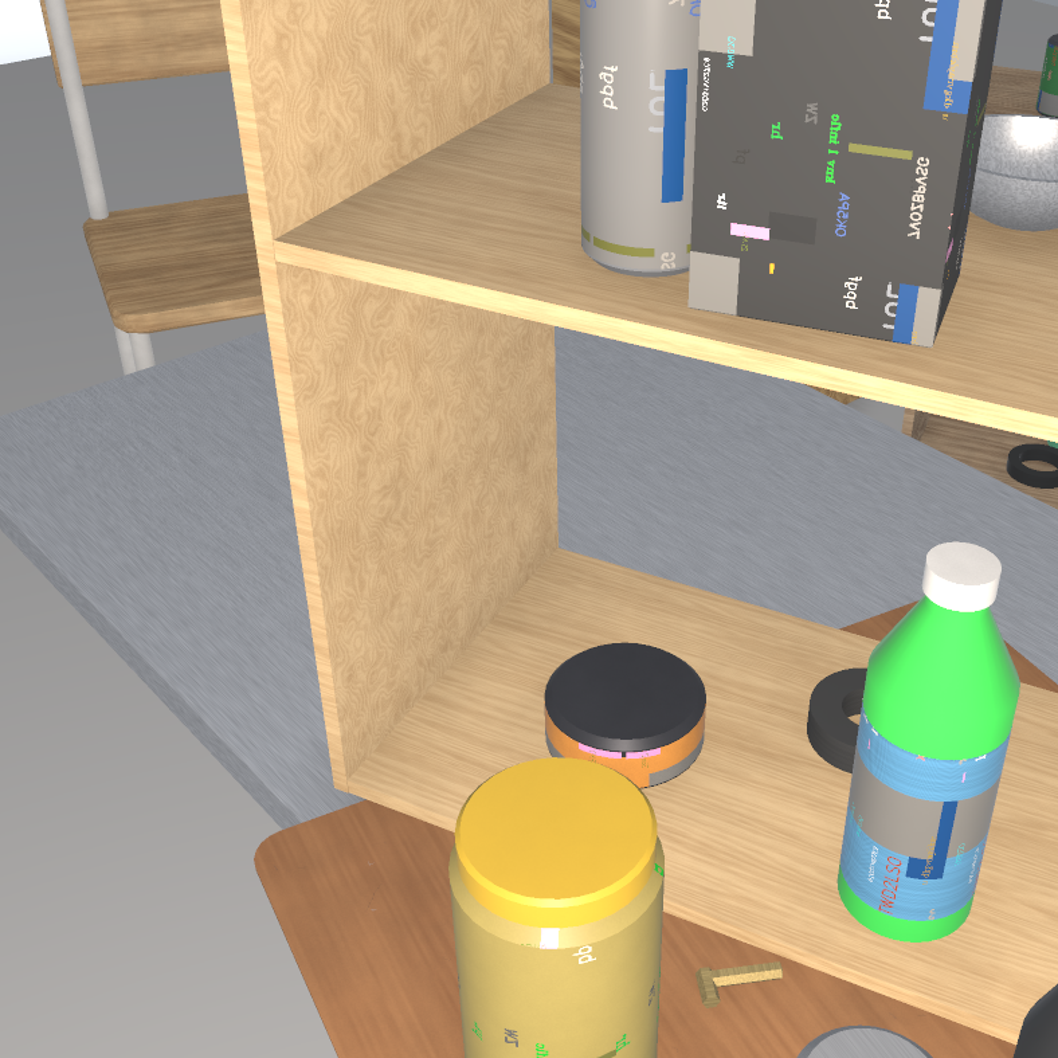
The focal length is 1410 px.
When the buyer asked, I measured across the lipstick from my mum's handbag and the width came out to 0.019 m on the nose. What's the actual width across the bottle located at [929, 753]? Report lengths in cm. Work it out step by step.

Distance from the camera ≈ 59.9 cm
Opposite edges: (859, 727), (1004, 756)
Size in the image = √((1004 − 859)² + (756 − 727)²) = 148 px
True size = distance from the camera × size in the image / focal length = 59.9 × 148 / 1410 = 6.3 cm
